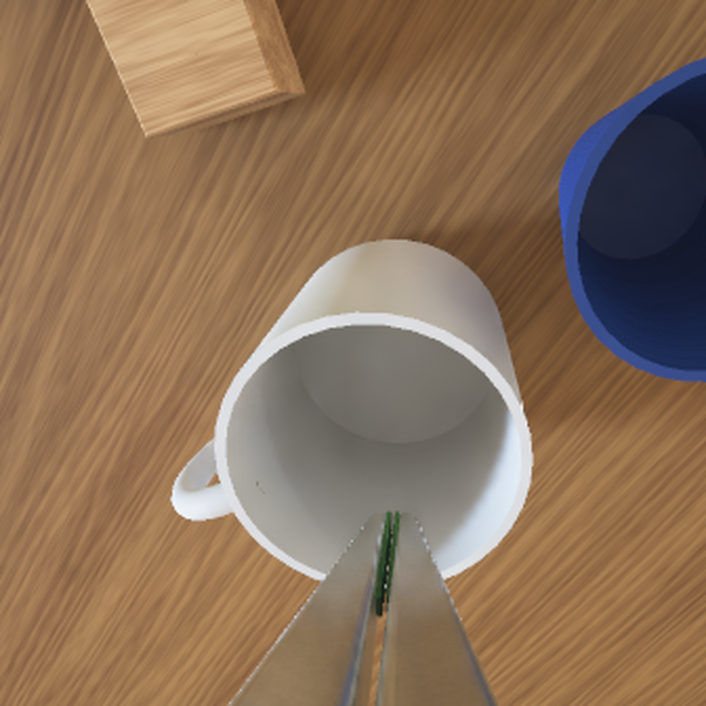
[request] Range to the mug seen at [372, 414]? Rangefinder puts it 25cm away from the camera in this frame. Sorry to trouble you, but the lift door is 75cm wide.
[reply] 25cm
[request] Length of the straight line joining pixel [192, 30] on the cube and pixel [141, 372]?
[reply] 12.5cm
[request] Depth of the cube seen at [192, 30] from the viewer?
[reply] 18.2cm
